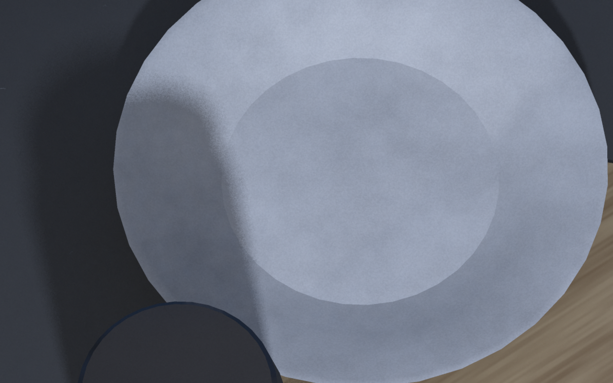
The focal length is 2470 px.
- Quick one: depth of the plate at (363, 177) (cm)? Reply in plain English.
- Roughly 104.3 centimetres from the viewpoint.
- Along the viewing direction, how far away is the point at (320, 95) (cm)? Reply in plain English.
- It's 106.1 centimetres away.
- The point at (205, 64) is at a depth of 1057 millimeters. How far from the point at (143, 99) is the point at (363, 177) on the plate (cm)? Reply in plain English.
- I get 9.9 centimetres.
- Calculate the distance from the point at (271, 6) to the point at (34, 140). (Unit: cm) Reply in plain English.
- I get 11.8 centimetres.
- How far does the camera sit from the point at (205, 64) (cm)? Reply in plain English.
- Based on your figure, 105.7 centimetres.
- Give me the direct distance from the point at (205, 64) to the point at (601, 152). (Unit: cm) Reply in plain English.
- 17.3 centimetres
